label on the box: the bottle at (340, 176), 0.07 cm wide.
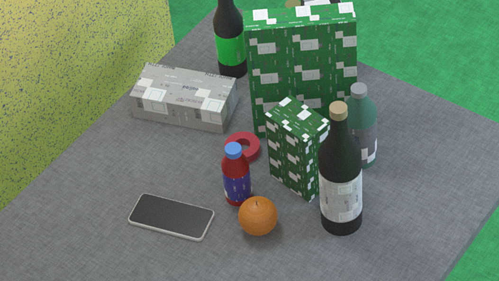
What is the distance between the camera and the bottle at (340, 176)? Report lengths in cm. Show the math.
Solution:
0.07 cm can't be right, so I'll go by the picture.
Physical size ≈ 7.4 cm
Opposite edges: (318, 169), (361, 167)
Size in pixels = √((361 − 318)² + (169 − 167)²) = 43 px
Focal length ≈ 1220 px
Depth = focal length × physical size / size in pixels = 1220 × 7.4 / 43 = 210.0 cm
